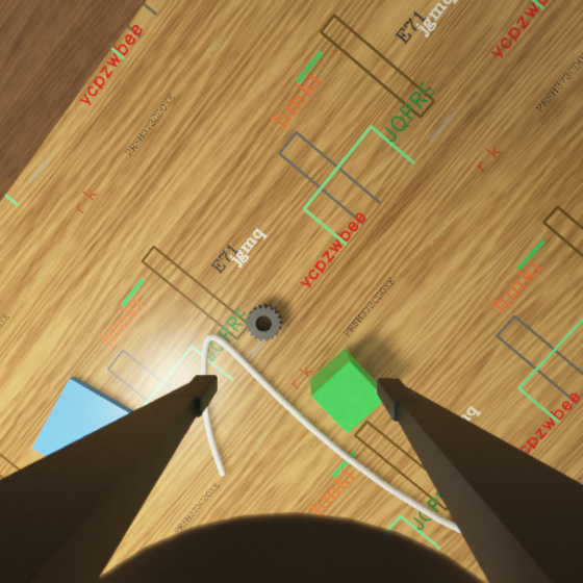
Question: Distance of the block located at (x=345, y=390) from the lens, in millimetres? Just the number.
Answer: 310

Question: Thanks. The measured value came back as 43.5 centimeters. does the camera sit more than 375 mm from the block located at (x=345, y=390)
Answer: Yep.

